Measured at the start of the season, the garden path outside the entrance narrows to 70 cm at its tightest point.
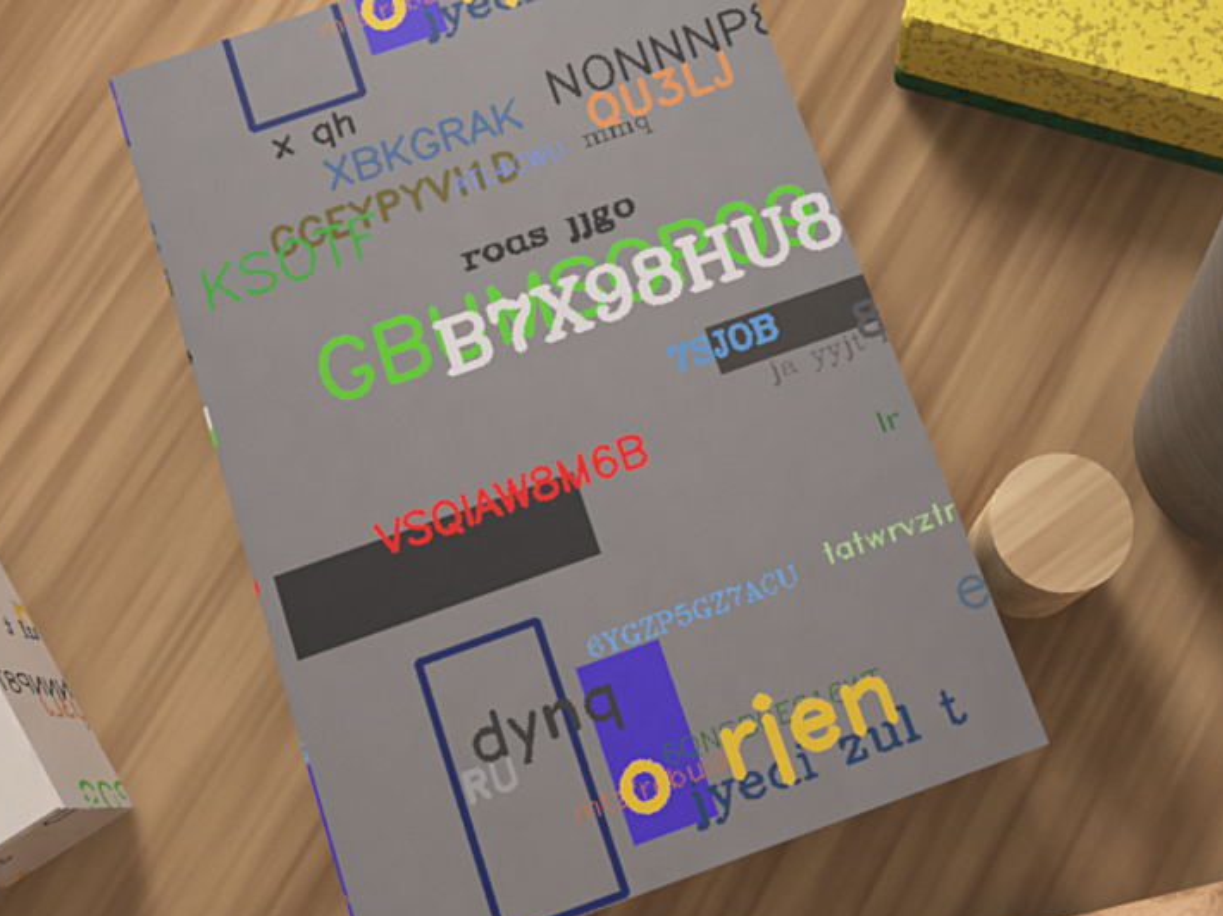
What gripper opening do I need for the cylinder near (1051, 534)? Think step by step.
Distance ≈ 25.9 cm
Endpoints: (982, 575), (1119, 485)
Size in pixels = √((1119 - 982)² + (575 - 485)²) = 164 px
Focal length ≈ 1290 px
Physical size = distance × size in pixels / focal length = 25.9 × 164 / 1290 = 3.3 cm
